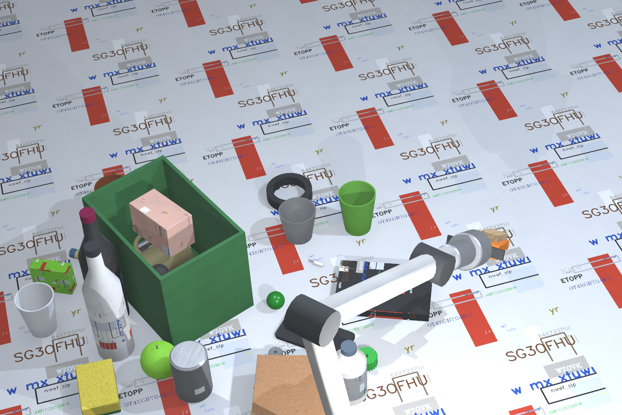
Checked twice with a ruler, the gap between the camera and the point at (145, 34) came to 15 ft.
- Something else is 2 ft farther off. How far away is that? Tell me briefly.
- Going by the figure you gave, it's 17 ft.
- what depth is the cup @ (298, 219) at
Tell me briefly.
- 12.5 ft from the camera.
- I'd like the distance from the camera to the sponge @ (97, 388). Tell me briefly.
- 11 ft from the camera.
